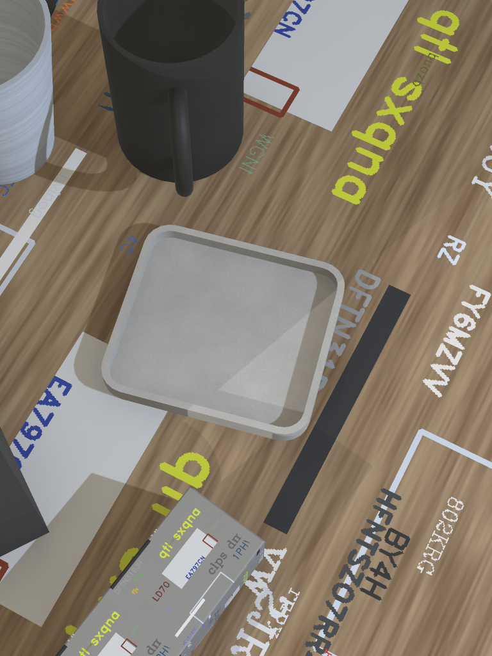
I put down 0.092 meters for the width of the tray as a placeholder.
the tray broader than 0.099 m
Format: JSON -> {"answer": true}
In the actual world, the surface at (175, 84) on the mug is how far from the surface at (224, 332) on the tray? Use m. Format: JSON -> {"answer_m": 0.14}
